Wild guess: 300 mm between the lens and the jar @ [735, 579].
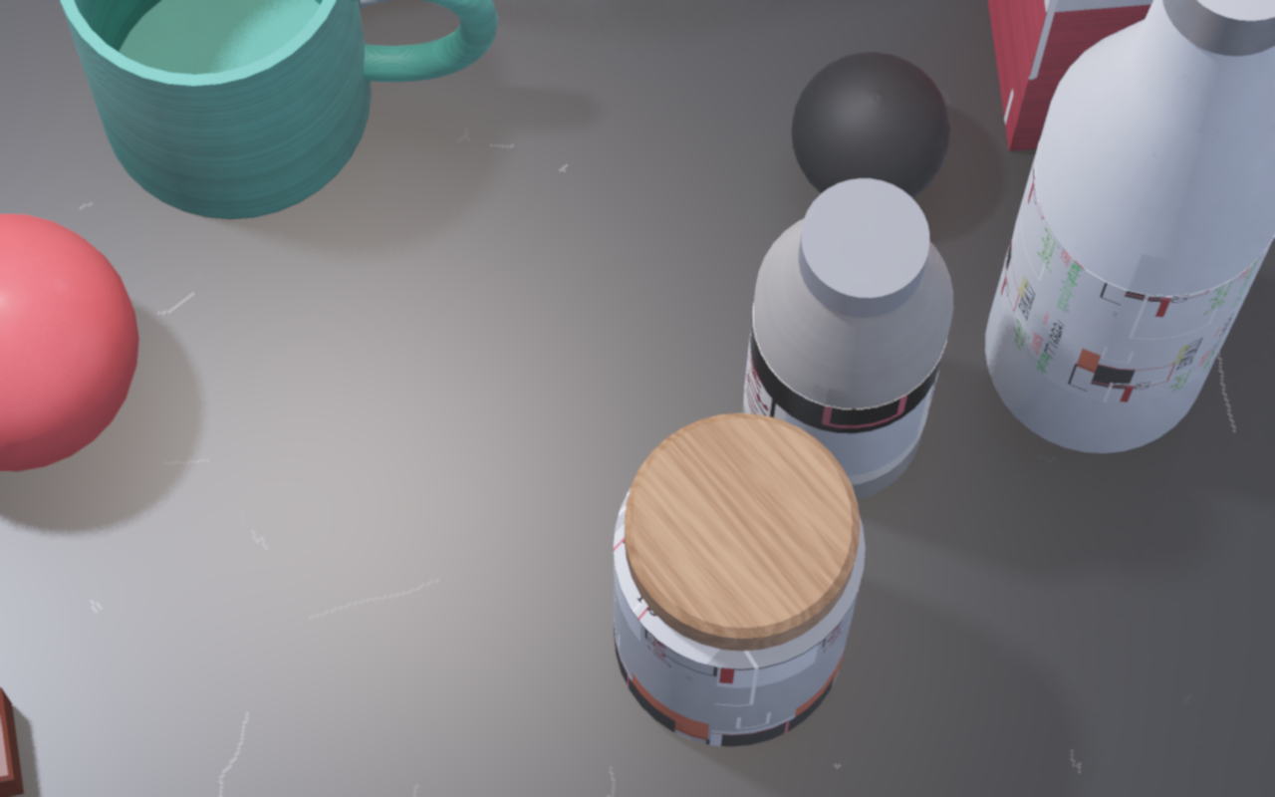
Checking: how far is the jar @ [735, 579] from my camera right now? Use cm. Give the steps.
Actual span ≈ 5.9 cm
Endpoints: (614, 551), (854, 608)
Apparent span = √((854 − 614)² + (608 − 551)²) = 247 px
Focal length ≈ 3390 px
Depth = focal length × actual span / apparent span = 3390 × 5.9 / 247 = 81.0 cm
